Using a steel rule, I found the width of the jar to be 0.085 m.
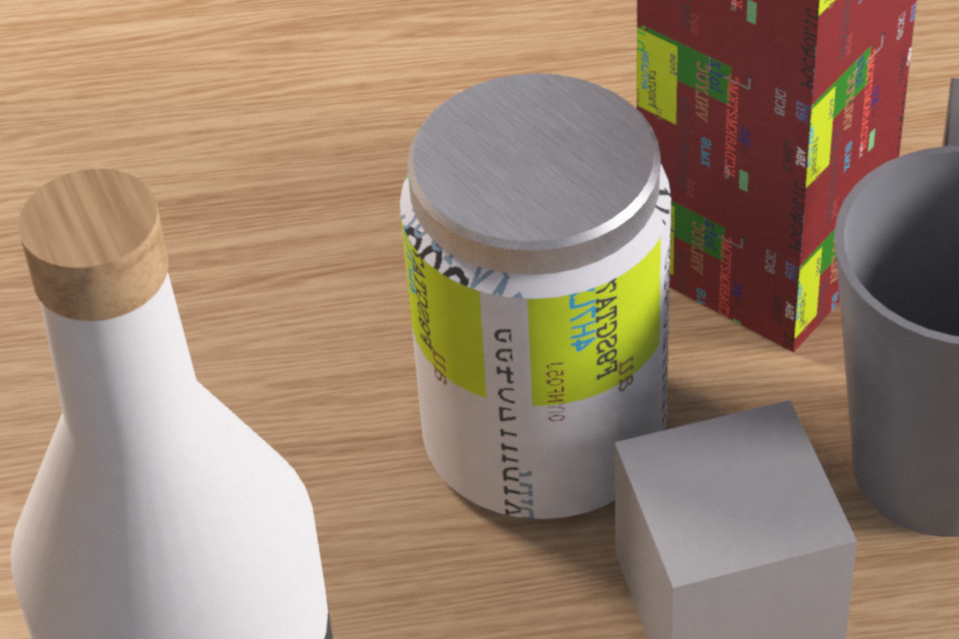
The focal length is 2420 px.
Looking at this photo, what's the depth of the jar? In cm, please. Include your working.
Actual span: about 8.5 cm (from the question)
Opposite edges: (408, 295), (668, 295)
Span in the image = 668 - 408 = 260 px
Depth = focal length * actual span / span in the image = 2420 * 8.5 / 260 = 79.1 cm
